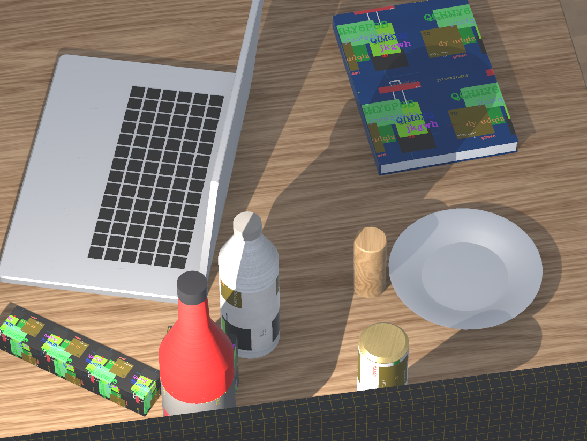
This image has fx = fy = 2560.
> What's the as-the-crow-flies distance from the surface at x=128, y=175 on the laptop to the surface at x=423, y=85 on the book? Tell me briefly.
Looks like 0.37 m.
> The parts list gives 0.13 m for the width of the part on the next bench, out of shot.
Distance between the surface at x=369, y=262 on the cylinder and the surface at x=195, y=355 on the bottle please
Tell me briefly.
I get 0.33 m.
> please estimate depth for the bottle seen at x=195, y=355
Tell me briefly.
Depth: 2.55 m.
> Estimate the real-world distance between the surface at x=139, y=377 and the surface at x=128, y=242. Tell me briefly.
Approximately 0.21 m.
